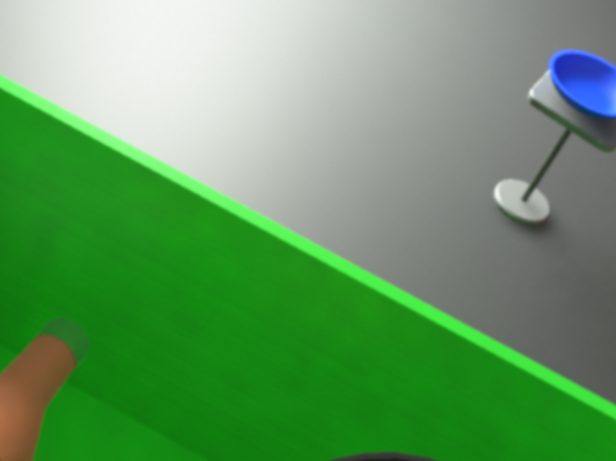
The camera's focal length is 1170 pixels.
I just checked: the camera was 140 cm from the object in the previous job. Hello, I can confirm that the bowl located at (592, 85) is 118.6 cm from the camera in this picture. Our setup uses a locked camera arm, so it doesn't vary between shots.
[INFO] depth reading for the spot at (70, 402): 90.7 cm
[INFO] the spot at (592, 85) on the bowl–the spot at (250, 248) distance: 55.6 cm
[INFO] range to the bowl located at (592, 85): 118.6 cm
